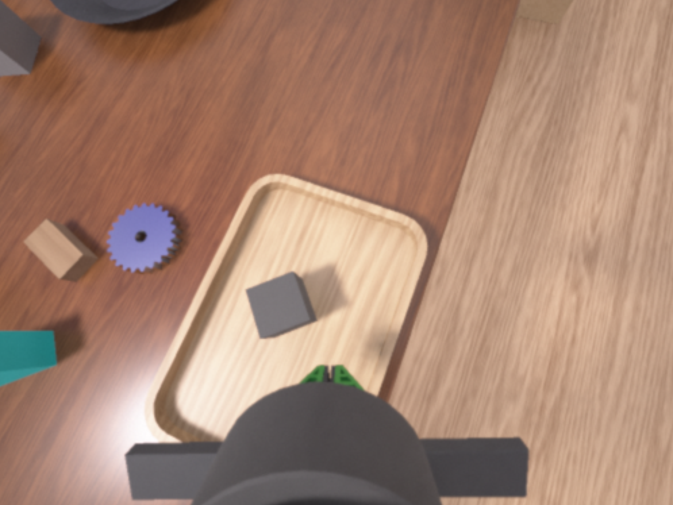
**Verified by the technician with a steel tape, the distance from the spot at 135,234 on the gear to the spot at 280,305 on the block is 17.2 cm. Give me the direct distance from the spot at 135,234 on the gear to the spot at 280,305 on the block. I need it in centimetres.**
17.2

